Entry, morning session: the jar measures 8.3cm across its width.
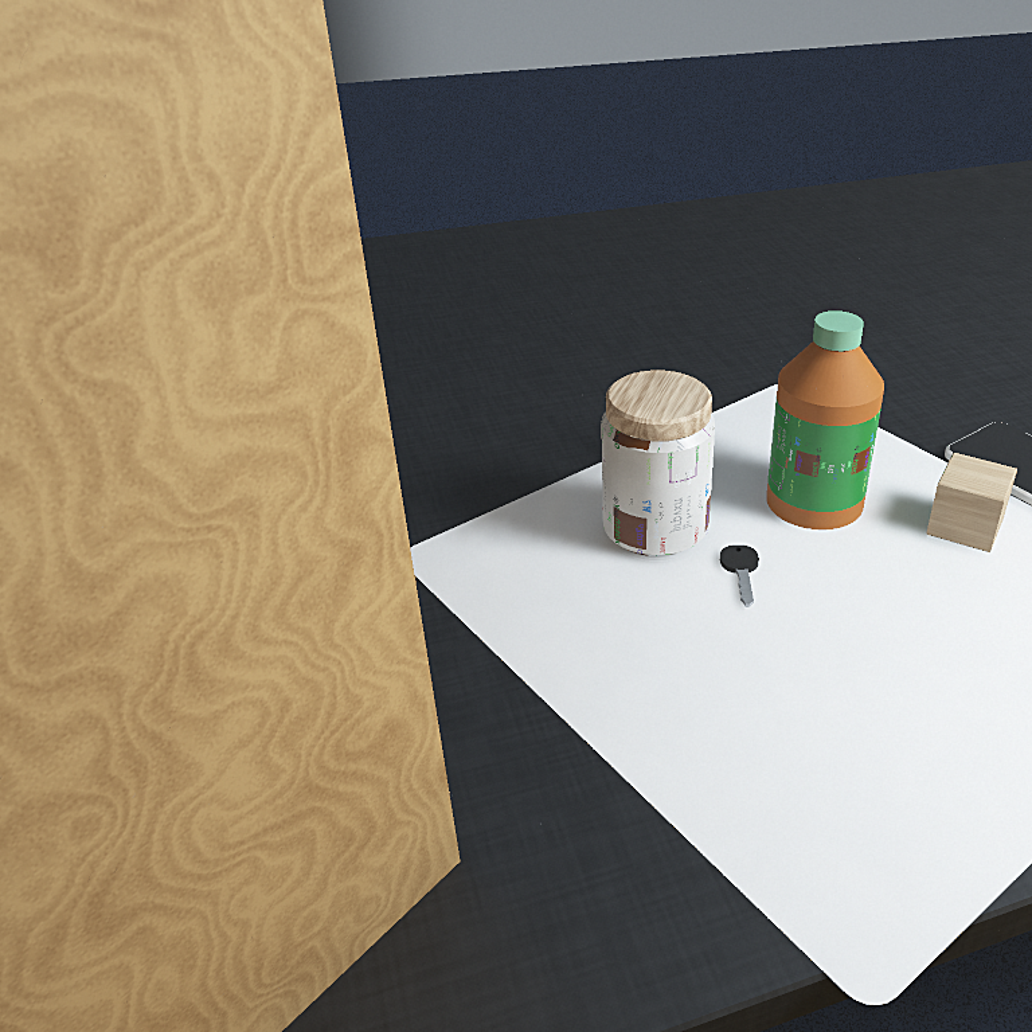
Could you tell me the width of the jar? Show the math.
Physical size = 8.3 cm (as stated)
Answer: 8.3 cm
